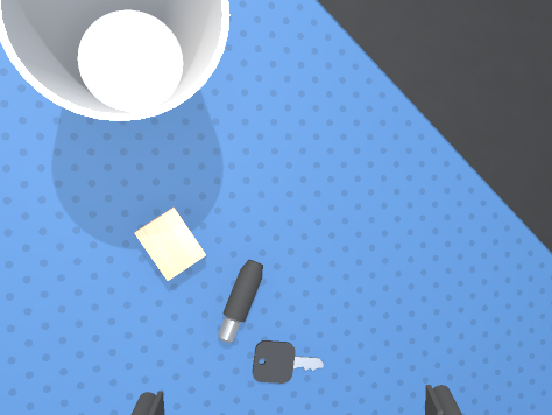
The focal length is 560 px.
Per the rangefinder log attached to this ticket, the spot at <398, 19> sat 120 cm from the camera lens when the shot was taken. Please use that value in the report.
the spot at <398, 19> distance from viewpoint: 120 cm
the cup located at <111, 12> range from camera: 29 cm
